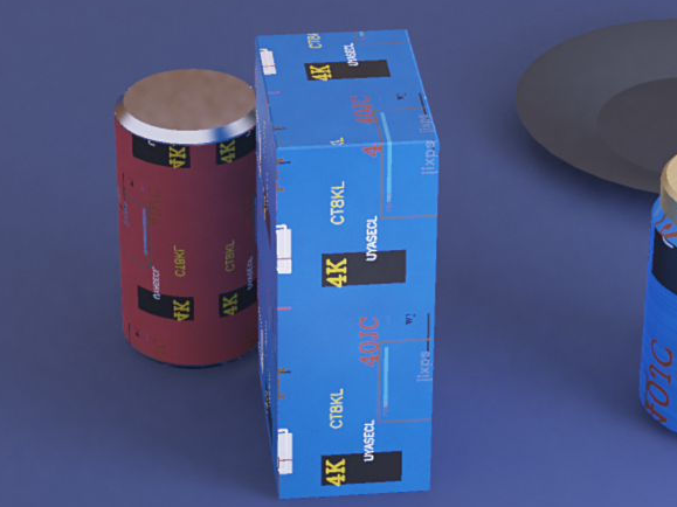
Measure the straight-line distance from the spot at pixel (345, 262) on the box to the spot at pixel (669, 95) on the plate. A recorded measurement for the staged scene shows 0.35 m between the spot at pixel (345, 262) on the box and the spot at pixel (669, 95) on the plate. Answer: 0.35 m
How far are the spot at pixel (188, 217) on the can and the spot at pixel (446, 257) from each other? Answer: 0.149 m
